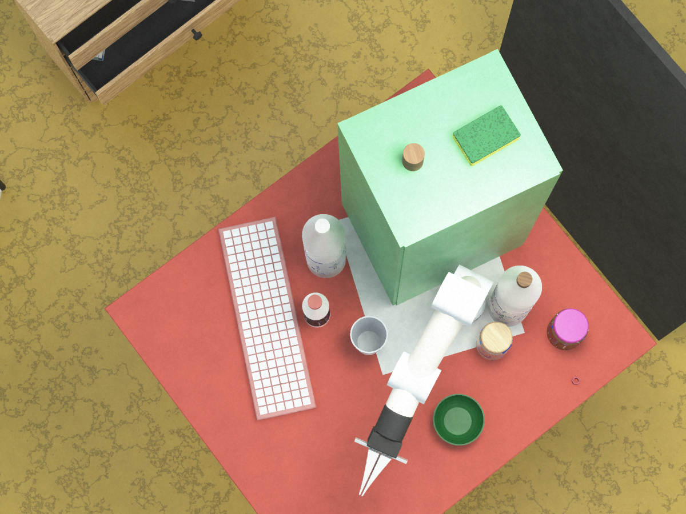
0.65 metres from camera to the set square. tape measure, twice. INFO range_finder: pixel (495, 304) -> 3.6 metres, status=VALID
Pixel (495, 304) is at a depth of 3.6 metres.
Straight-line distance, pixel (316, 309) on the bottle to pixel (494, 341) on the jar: 0.48 metres.
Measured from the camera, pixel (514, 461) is 4.84 metres away.
